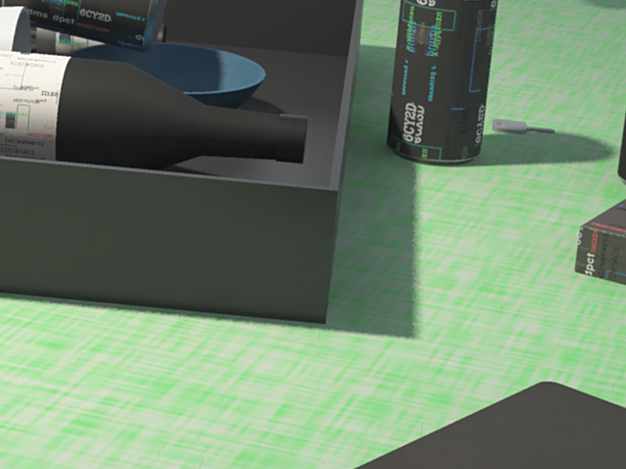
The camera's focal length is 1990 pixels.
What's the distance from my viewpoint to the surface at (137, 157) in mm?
1224 millimetres

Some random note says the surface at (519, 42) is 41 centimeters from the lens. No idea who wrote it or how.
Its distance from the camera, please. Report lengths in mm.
1741 millimetres

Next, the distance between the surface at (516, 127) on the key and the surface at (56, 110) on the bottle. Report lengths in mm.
395 millimetres

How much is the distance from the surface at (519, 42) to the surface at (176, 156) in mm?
584 millimetres

